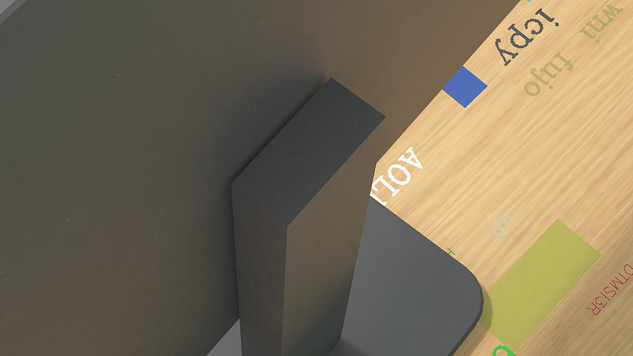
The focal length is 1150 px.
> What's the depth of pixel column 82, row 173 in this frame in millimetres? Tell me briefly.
Somewhere near 294 millimeters.
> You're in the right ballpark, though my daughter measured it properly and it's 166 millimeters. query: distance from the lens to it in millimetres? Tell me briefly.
That's 166 millimeters.
